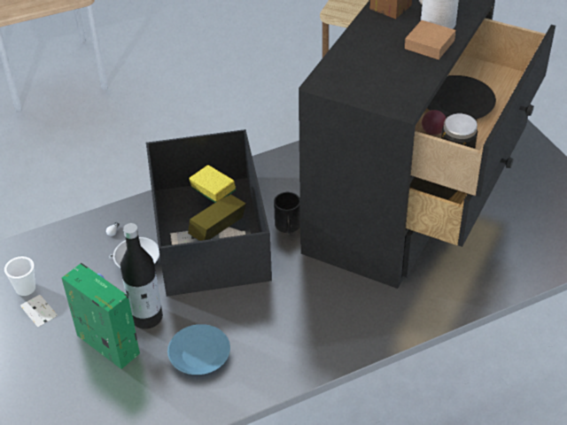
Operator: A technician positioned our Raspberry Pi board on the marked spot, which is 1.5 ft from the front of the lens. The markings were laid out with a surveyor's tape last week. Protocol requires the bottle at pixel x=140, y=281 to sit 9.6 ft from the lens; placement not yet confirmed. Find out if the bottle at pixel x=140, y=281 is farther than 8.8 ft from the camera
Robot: no
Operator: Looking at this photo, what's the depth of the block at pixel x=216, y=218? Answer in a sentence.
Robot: Relative to the camera, the block at pixel x=216, y=218 sits at a depth of 8 ft.
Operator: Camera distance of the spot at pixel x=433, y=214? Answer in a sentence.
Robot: The z-distance from the camera to the spot at pixel x=433, y=214 is 7.3 ft.
